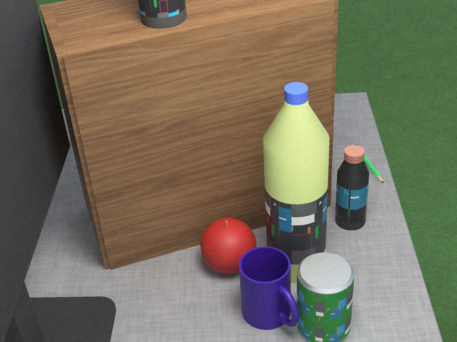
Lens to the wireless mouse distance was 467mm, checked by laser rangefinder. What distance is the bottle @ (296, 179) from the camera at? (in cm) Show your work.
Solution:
Physical size ≈ 8.5 cm
Opposite edges: (264, 182), (327, 182)
Size in pixels = 327 - 264 = 63 px
Focal length ≈ 730 px
Distance = focal length · physical size / size in pixels = 730 · 8.5 / 63 = 98.5 cm
